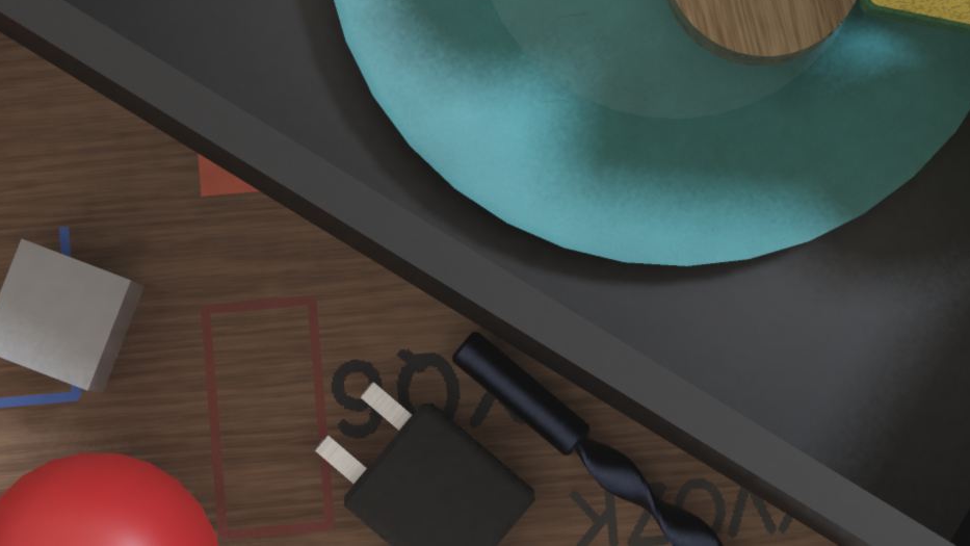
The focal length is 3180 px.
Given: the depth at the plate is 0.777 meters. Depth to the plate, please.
0.777 meters
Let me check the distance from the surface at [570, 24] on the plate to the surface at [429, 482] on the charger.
0.117 meters
